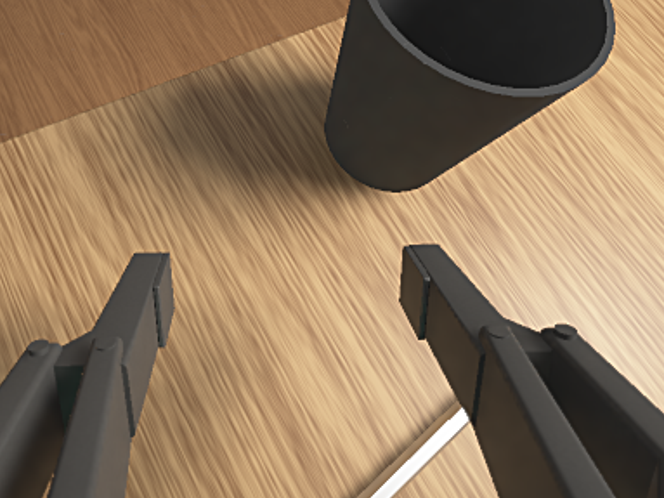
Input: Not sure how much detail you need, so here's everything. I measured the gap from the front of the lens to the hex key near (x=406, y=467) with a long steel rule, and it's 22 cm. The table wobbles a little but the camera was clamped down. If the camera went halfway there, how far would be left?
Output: 11 cm
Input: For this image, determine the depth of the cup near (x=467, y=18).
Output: 24.5 cm
